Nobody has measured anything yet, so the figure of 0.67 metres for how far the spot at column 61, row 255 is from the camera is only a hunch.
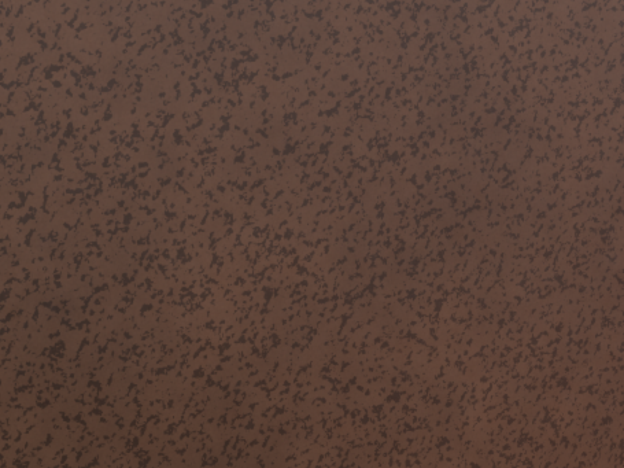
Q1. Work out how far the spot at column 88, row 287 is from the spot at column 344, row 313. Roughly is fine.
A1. 0.08 metres

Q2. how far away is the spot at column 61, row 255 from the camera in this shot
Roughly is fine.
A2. 0.49 metres

